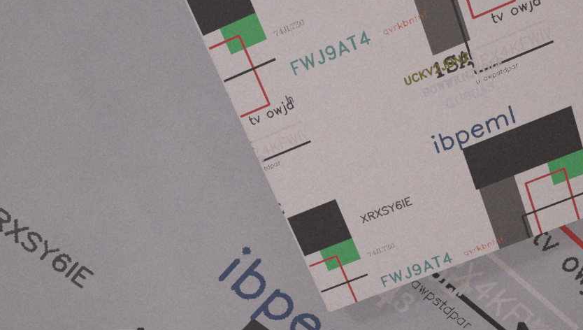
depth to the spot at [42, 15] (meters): 0.255
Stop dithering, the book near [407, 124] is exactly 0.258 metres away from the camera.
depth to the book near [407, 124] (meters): 0.258
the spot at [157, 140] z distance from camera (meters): 0.296
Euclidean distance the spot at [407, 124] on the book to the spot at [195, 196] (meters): 0.127
